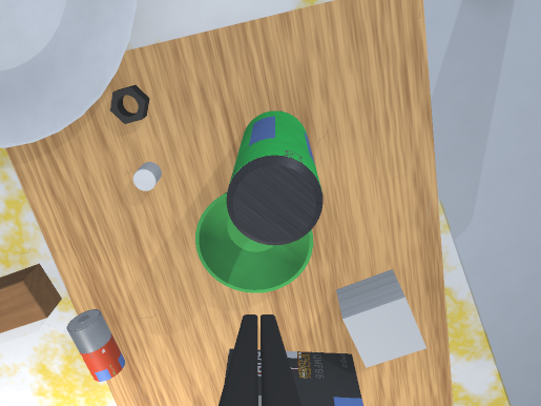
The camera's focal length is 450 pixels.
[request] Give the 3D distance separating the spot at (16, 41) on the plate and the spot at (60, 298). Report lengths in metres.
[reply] 0.234
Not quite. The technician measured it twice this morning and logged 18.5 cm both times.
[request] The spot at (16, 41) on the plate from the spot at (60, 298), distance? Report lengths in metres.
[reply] 0.185
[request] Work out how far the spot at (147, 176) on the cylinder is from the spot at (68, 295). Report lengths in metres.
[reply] 0.129
